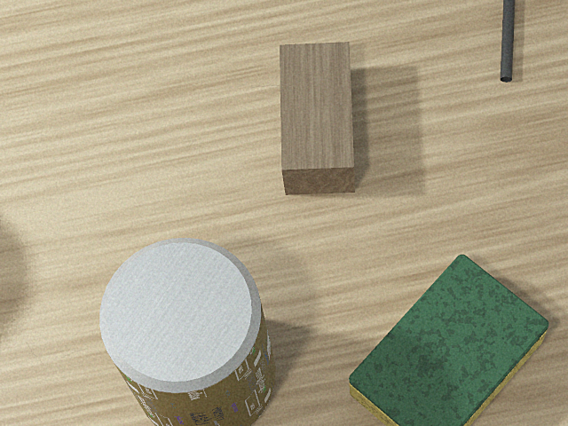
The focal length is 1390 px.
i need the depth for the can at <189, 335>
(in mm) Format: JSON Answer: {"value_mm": 626}
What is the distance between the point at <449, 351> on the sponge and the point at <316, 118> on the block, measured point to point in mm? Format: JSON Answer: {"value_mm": 145}
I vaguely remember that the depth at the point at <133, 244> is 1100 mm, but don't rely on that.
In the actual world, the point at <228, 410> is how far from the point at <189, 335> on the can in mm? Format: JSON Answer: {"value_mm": 60}
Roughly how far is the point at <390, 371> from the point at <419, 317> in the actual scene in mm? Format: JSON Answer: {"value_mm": 32}
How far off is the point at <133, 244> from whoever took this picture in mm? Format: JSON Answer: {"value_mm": 763}
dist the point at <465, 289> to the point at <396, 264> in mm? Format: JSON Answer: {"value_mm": 52}
